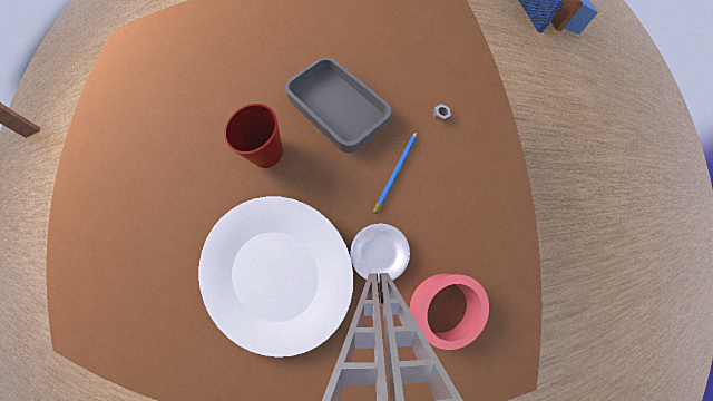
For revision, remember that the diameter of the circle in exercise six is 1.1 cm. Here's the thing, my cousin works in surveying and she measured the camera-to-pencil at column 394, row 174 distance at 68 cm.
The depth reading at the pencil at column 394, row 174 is 68 cm.
